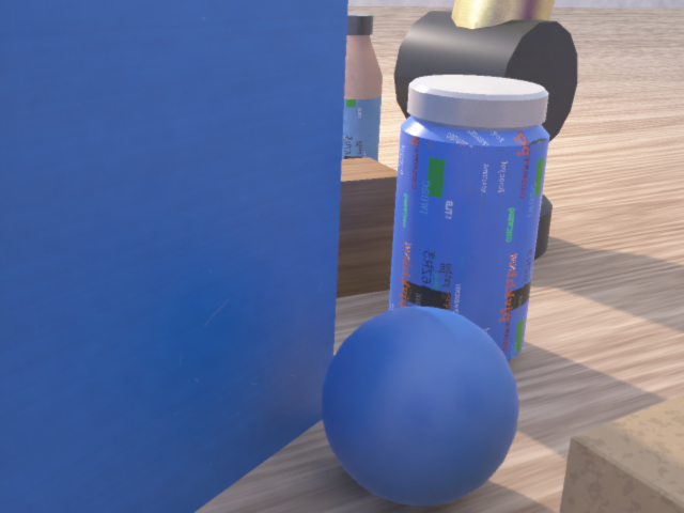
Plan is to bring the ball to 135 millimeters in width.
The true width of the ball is 64 millimeters.
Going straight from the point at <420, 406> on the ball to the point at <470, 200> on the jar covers 120 millimeters.
